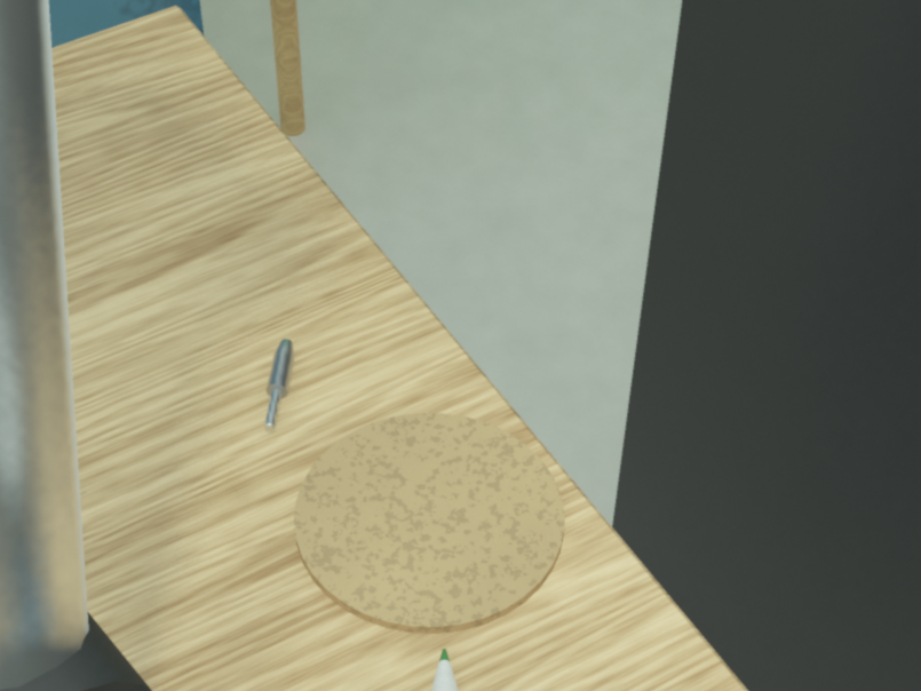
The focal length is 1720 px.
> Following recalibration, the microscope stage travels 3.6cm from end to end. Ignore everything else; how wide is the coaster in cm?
9.3 centimeters.
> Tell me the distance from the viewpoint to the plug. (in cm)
63.3 centimeters.
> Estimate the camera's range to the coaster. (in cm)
59.4 centimeters.
